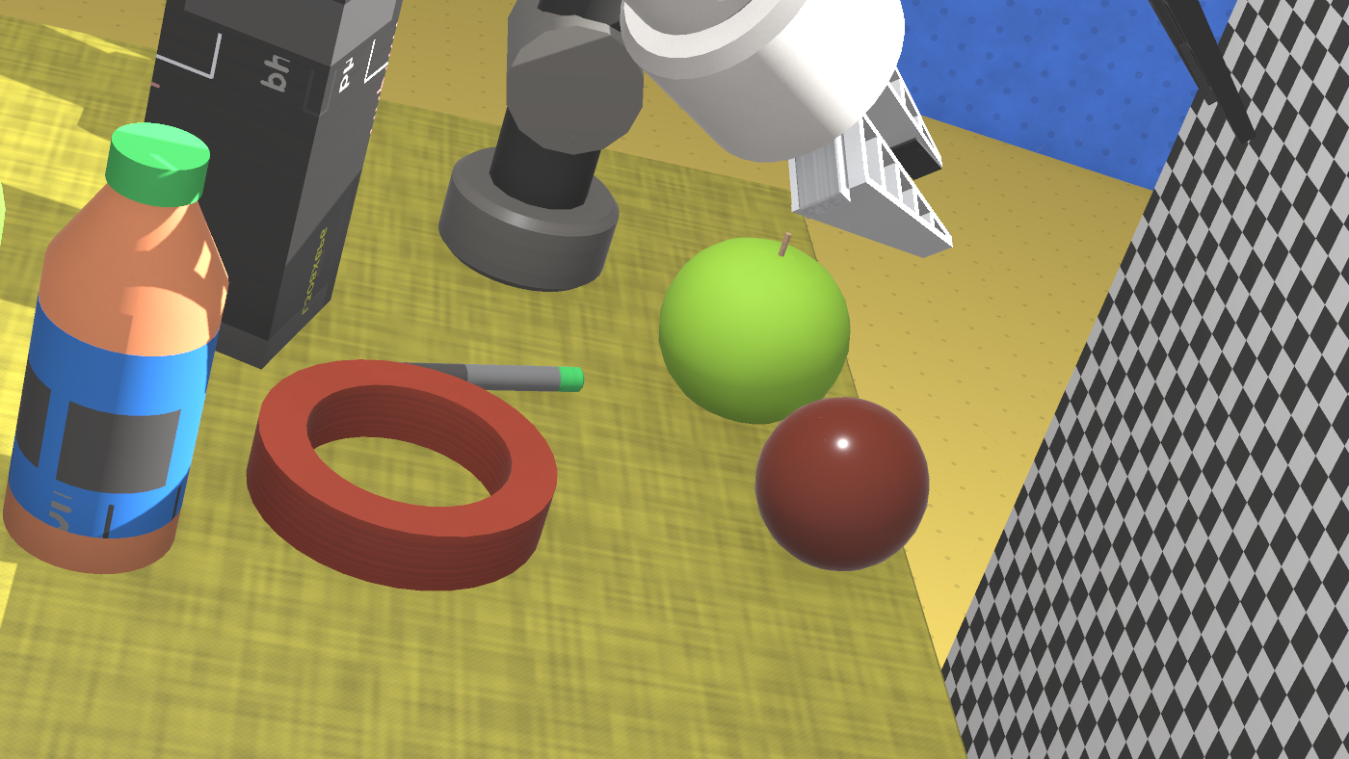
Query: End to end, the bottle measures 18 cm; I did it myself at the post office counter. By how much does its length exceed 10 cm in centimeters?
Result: It works out to 8 cm.
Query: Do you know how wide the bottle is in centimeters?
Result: 6.7 cm
